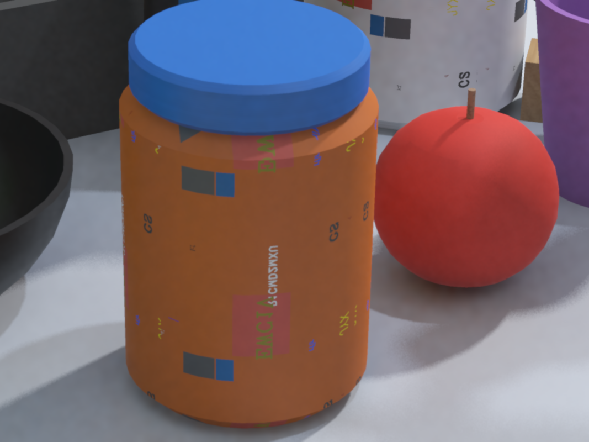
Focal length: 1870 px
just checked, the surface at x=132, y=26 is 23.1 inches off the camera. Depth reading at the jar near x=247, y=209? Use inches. ~16.5 inches.
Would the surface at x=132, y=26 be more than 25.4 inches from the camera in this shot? No.
